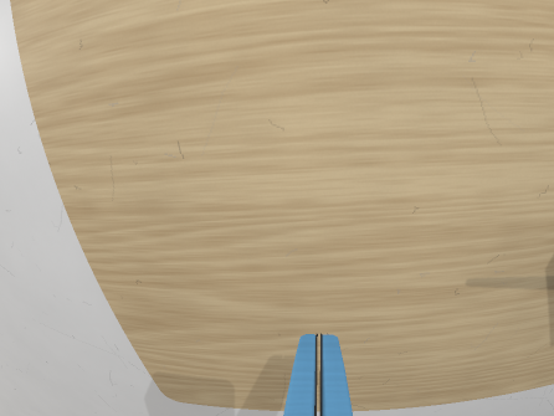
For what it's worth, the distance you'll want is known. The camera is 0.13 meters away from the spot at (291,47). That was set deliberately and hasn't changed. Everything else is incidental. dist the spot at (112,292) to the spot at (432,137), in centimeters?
approx. 19.5cm
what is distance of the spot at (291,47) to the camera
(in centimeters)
13cm
